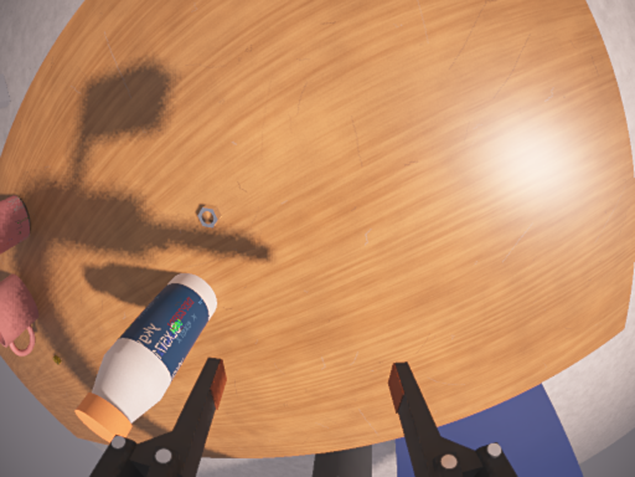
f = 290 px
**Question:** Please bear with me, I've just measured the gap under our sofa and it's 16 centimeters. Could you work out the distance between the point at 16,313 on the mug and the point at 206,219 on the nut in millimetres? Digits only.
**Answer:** 362

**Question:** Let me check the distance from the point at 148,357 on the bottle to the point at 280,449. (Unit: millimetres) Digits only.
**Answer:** 276

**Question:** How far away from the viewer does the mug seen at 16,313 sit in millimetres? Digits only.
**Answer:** 234

